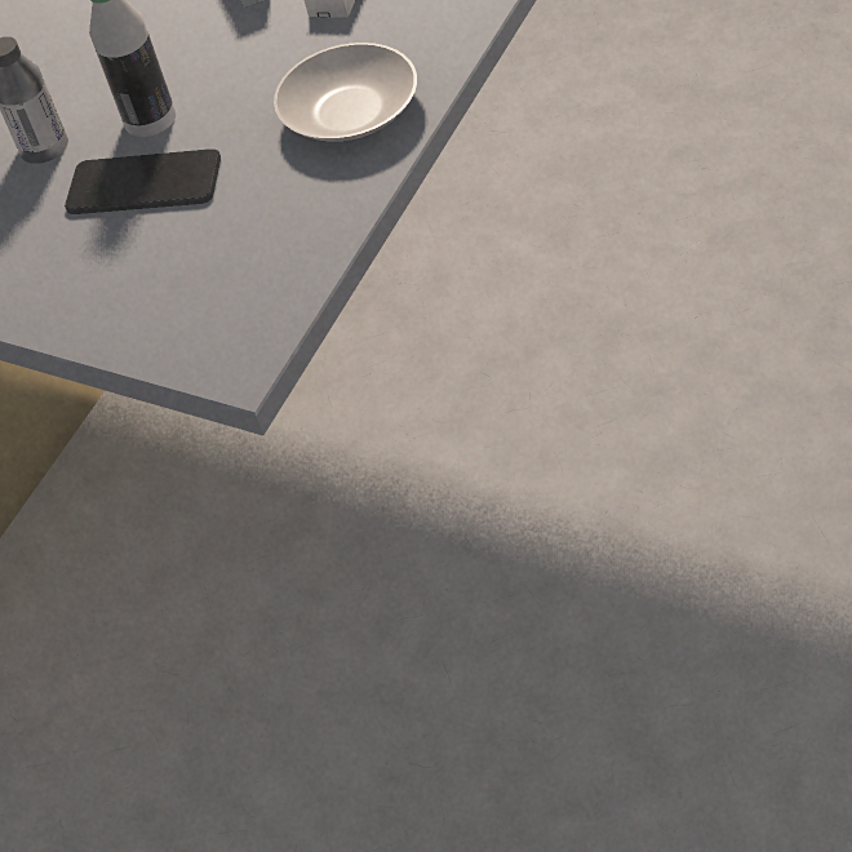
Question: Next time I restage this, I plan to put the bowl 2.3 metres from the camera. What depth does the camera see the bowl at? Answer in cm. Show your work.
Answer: True size ≈ 13.9 cm
Edges: (275, 110), (415, 75)
Size in pixels = √((415 - 275)² + (110 - 75)²) = 144 px
Focal length ≈ 1740 px
Distance = focal length × true size / size in pixels = 1740 × 13.9 / 144 = 168.0 cm
